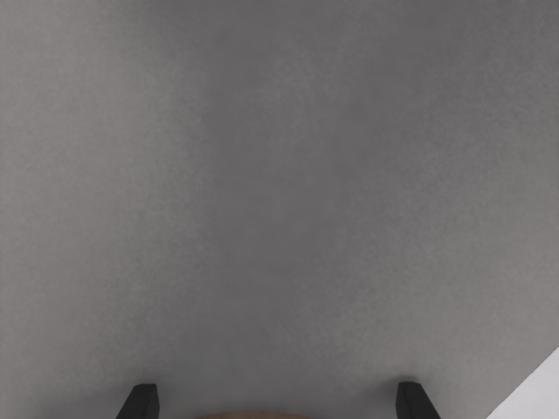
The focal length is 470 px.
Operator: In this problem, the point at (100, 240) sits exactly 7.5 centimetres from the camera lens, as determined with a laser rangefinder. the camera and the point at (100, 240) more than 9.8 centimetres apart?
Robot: no
